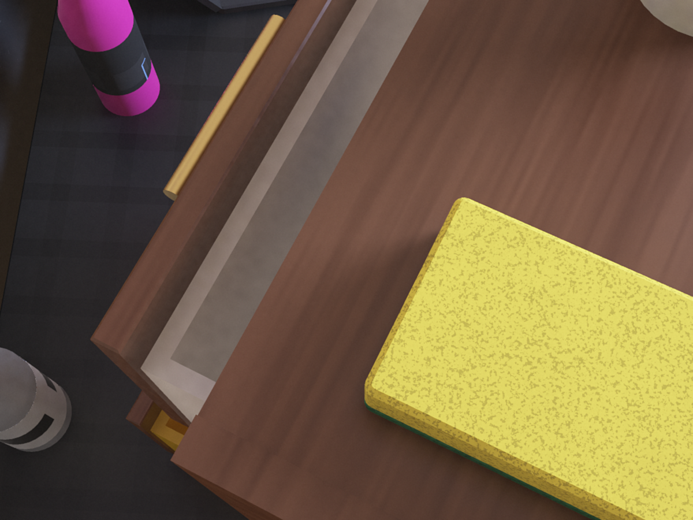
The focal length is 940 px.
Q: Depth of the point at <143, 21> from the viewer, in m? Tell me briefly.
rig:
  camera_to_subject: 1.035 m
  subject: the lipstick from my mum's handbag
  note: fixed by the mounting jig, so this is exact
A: The camera is separated from the point at <143, 21> by 0.962 m.
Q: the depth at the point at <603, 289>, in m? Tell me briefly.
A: The distance between the lens and the point at <603, 289> is 0.28 m.
